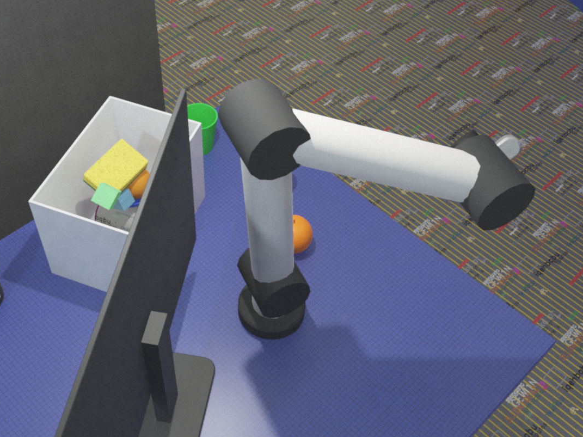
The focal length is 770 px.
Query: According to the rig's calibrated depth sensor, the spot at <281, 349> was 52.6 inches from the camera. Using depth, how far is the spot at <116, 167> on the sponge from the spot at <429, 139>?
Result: The segment joining the spot at <116, 167> on the sponge and the spot at <429, 139> has a length of 69.8 inches.
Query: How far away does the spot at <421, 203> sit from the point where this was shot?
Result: Relative to the camera, the spot at <421, 203> sits at a depth of 106.3 inches.
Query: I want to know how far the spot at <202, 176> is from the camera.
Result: The z-distance from the camera to the spot at <202, 176> is 58.7 inches.
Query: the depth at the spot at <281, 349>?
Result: Along the camera's viewing axis, the spot at <281, 349> is 52.6 inches out.
